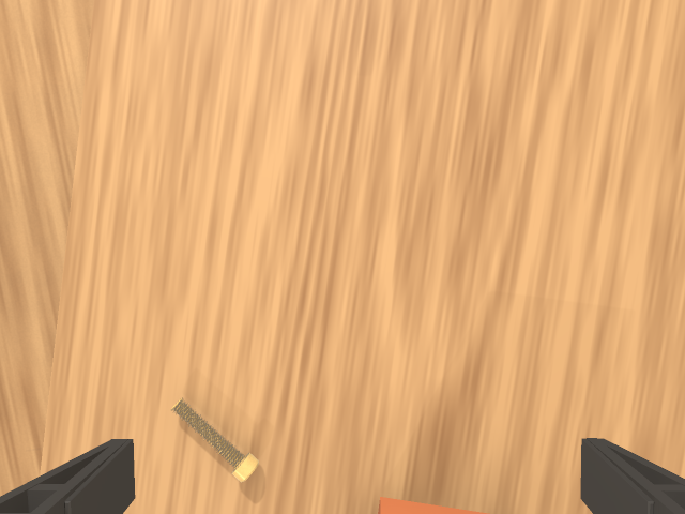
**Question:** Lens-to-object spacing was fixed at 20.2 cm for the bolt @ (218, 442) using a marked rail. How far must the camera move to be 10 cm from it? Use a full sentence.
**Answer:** Going by the figure you gave, it's 10.2 cm.

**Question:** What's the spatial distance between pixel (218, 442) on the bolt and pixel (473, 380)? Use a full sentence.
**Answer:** A straight line from pixel (218, 442) on the bolt to pixel (473, 380) would be 9.2 cm long.

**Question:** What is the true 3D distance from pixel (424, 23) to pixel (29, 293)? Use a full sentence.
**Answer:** Between pixel (424, 23) and pixel (29, 293), the distance is 17.2 cm.

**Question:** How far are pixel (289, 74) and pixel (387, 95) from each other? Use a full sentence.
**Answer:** The direct distance between pixel (289, 74) and pixel (387, 95) works out to 3.5 cm.

